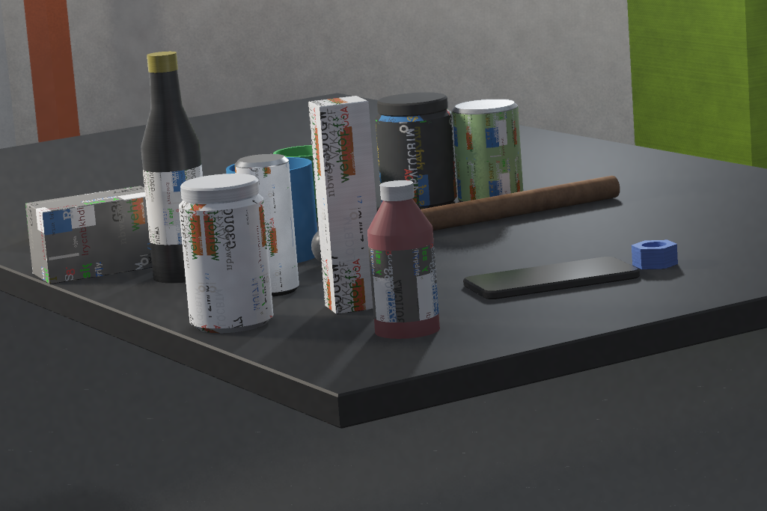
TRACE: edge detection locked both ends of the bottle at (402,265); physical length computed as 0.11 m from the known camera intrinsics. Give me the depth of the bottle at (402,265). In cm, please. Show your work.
Actual span = 11.0 cm, as given
Edges: (396, 180), (408, 338)
Span in pixels = sqrt((408 - 396)**2 + (338 - 180)**2) = 158 px
Focal length ~ 2520 px
Distance from the camera = focal length * actual span / span in pixels = 2520 * 11.0 / 158 = 175.4 cm
